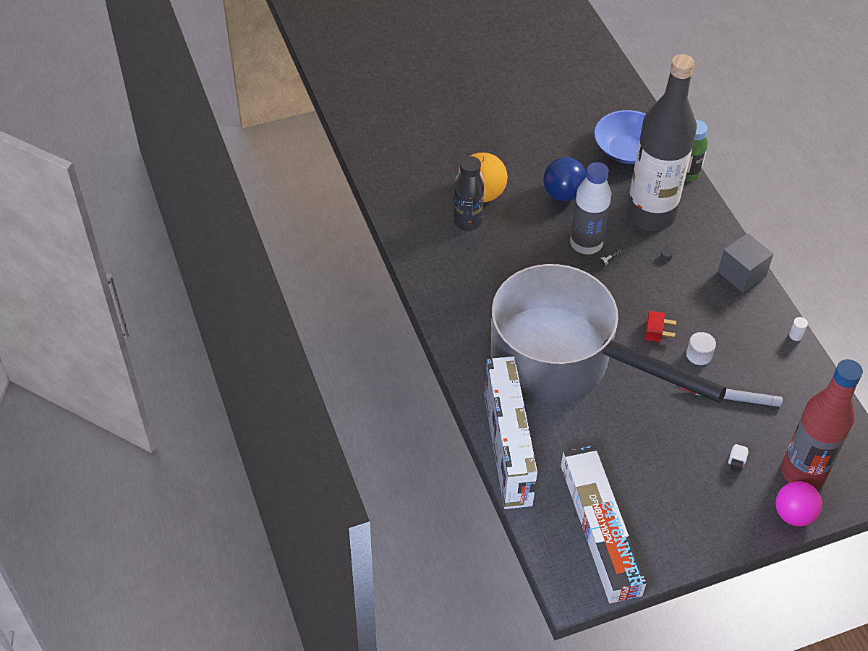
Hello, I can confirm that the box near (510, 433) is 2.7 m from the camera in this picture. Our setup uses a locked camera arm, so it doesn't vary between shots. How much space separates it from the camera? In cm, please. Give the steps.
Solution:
Distance ~ 270.0 cm (from the question)
No estimate is needed, so the answer is 270.0 cm.
